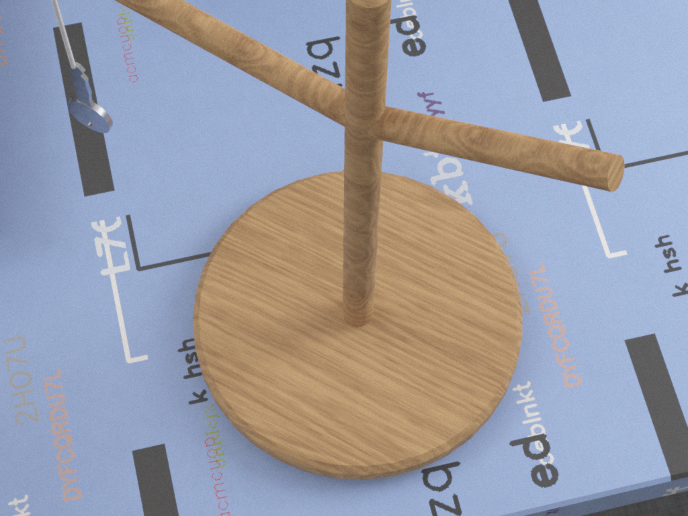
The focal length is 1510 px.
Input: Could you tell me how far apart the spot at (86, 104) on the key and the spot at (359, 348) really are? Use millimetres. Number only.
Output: 164
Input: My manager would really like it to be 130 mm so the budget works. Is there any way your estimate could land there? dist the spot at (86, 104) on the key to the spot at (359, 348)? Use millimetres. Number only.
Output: 164
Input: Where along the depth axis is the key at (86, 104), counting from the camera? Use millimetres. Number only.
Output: 648
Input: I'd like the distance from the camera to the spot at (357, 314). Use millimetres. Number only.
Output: 679
